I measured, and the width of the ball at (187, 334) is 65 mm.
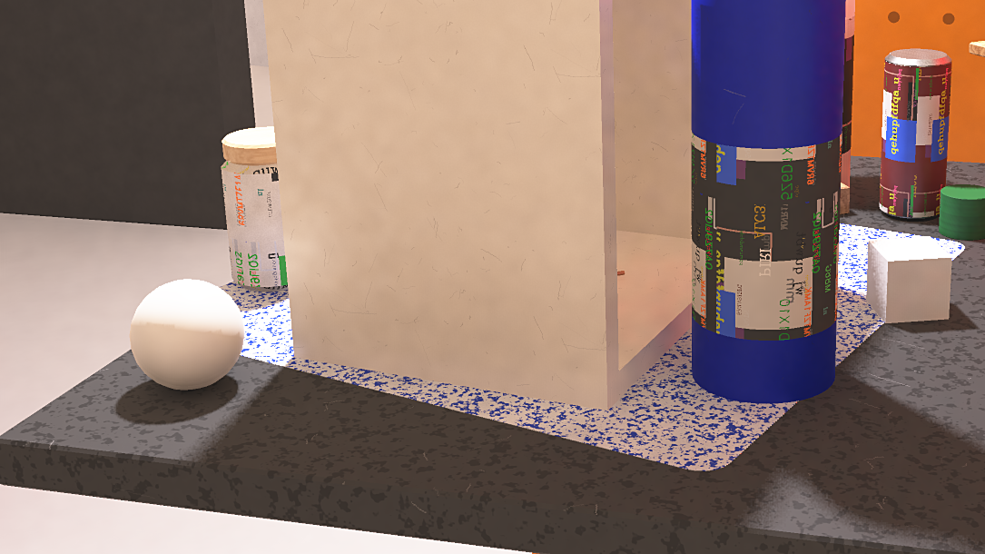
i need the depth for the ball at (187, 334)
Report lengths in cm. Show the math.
Real size = 6.5 cm (your figure)
Opposite edges: (130, 334), (243, 334)
Apparent size = 243 − 130 = 113 px
Focal length ≈ 1450 px
Distance from the camera = focal length × real size ÷ apparent size = 1450 × 6.5 ÷ 113 = 83.4 cm
